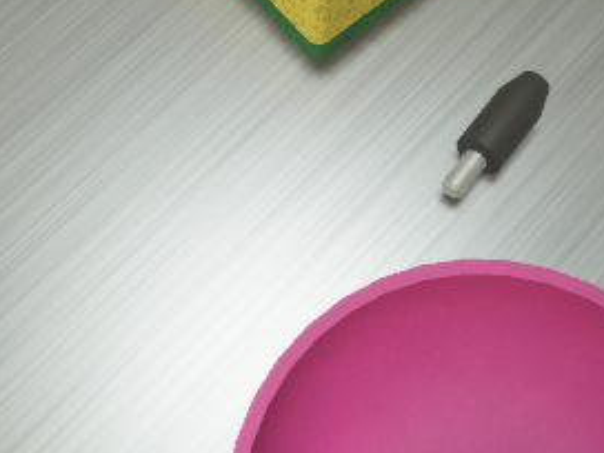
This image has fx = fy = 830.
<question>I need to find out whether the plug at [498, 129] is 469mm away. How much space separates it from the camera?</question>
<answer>about 183mm</answer>
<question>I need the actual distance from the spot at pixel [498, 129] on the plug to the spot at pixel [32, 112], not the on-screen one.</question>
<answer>about 107mm</answer>
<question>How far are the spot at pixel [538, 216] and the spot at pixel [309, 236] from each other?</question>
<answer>about 52mm</answer>
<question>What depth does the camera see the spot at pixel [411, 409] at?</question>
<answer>about 170mm</answer>
